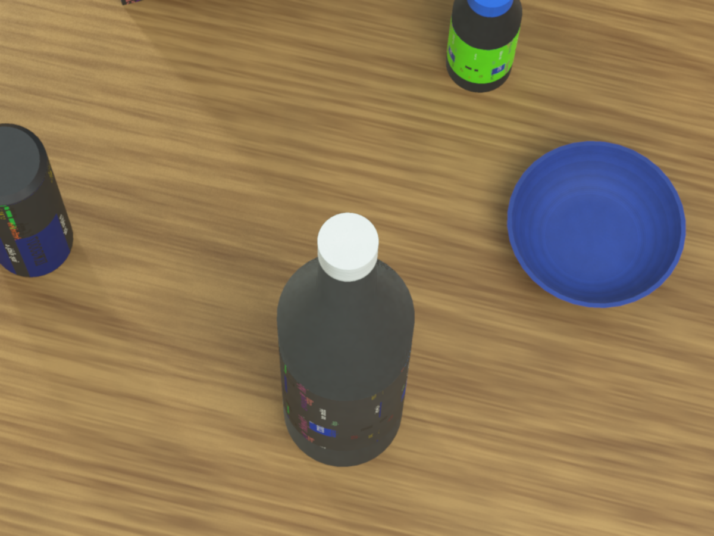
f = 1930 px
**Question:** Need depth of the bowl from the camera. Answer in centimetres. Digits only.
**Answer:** 127.9

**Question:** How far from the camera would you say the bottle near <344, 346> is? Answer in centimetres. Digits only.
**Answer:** 102.8

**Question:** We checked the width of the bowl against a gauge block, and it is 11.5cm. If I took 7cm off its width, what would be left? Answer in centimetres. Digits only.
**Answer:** 4.5

